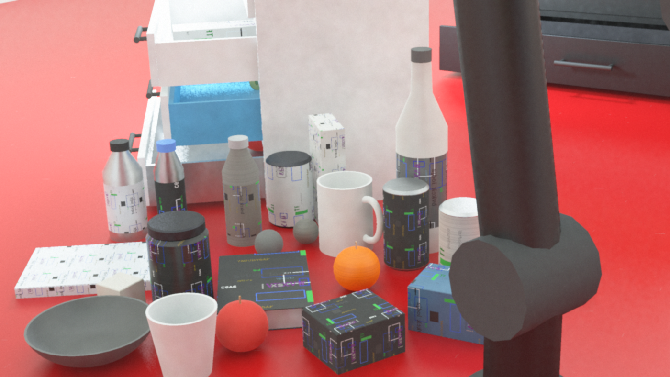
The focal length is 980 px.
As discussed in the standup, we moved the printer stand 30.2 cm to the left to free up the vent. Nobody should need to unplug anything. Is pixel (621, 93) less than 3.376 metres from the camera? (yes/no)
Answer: Yes
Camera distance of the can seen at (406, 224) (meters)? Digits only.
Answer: 1.378
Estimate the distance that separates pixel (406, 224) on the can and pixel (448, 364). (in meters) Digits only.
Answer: 0.271
